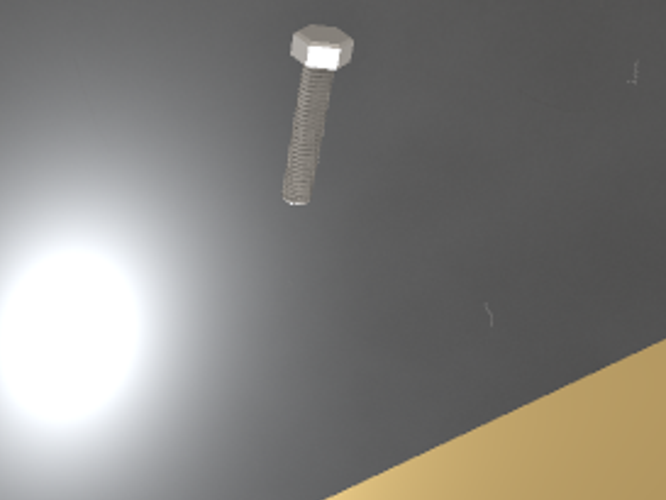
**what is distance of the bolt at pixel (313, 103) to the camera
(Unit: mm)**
about 190 mm

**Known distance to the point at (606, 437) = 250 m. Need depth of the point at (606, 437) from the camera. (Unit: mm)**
Roughly 249 mm. The 250 m figure must have the wrong number or unit.

